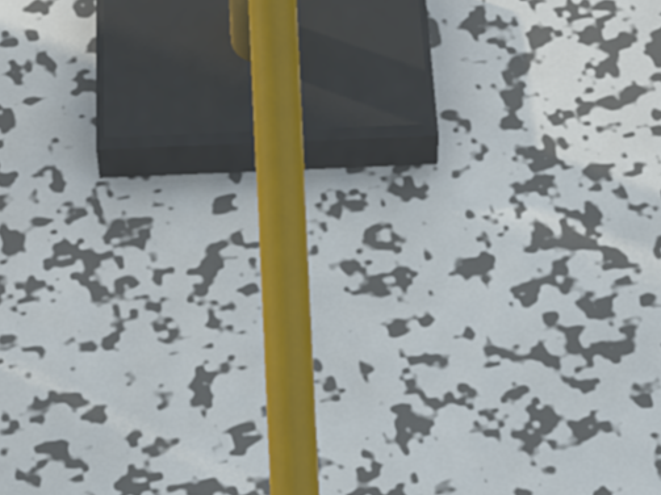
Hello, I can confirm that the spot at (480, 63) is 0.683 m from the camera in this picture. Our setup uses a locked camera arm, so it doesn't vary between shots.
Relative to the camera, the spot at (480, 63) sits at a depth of 0.683 m.
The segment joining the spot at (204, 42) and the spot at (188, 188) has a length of 0.037 m.
